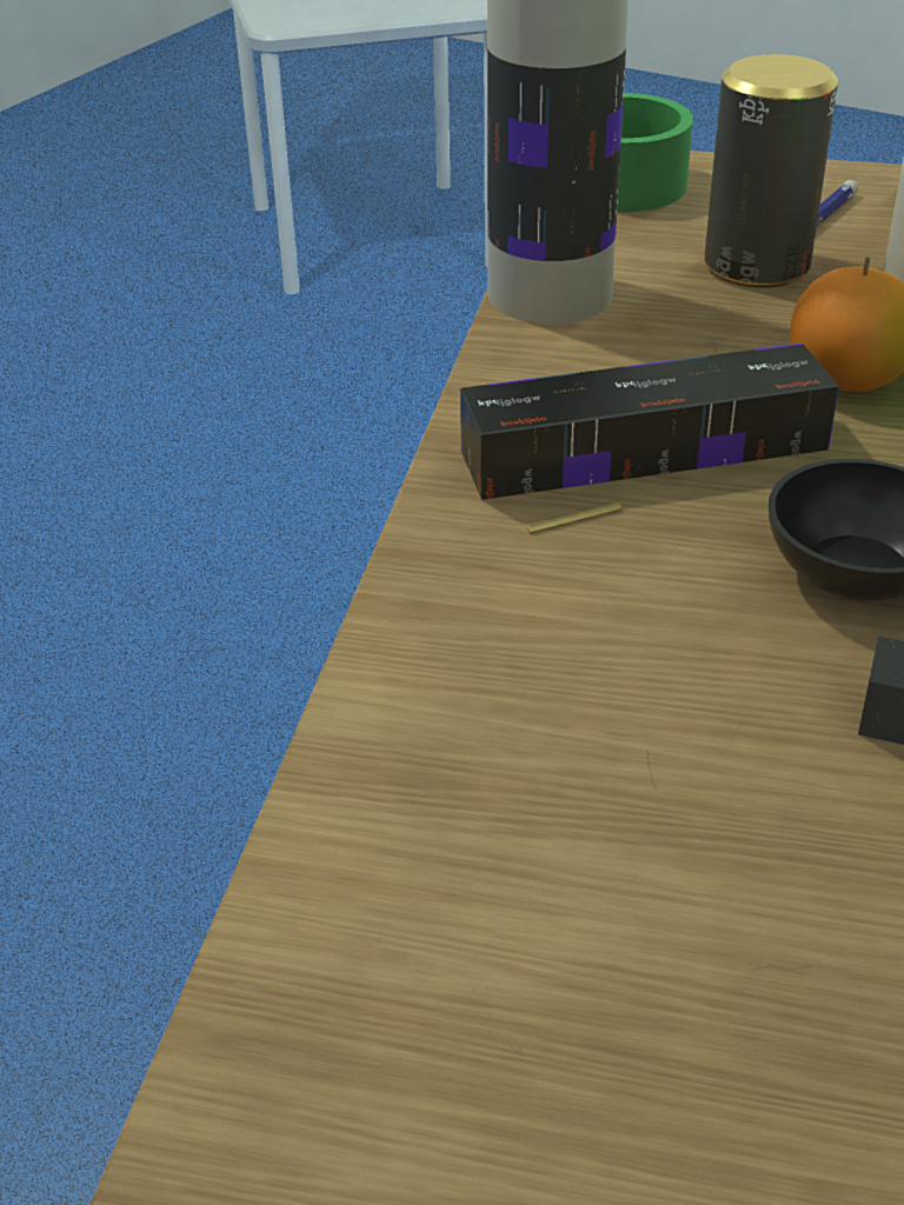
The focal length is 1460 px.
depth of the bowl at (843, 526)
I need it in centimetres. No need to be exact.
69
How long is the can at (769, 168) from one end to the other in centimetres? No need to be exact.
13
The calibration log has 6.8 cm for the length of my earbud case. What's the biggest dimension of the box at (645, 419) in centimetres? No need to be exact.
19
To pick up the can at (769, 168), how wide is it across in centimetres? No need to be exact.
6
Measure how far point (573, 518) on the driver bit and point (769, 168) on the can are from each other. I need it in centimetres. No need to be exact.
28
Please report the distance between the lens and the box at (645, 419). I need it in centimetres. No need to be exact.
71
